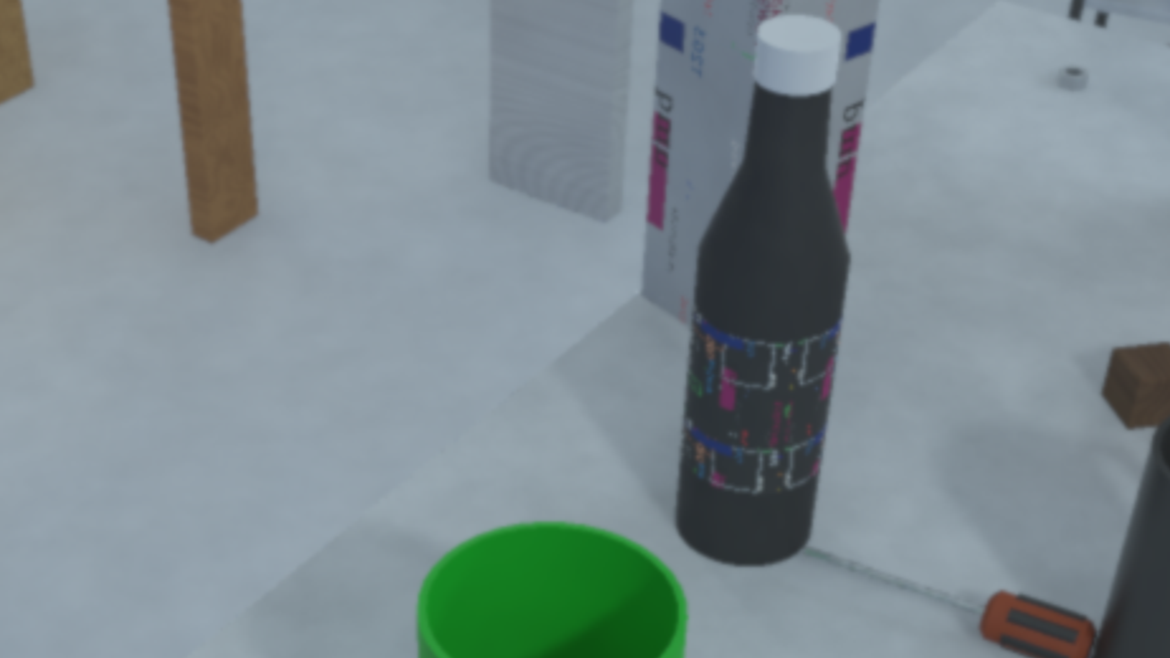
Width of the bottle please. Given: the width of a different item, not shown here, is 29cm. Close to 5.8cm.
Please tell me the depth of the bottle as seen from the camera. Roughly 77.2cm.
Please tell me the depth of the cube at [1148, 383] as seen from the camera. The camera is 90.7cm from the cube at [1148, 383].
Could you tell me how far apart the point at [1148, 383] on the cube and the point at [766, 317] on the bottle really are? Just about 23.9cm.
